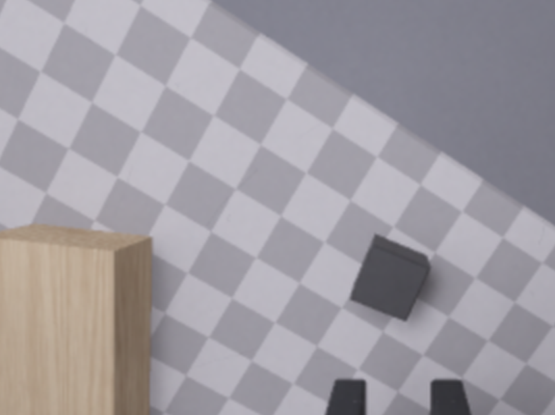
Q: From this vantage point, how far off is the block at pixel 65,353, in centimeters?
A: 22.8
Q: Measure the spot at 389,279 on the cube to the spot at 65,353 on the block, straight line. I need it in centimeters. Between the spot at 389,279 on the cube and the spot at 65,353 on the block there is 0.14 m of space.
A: 14
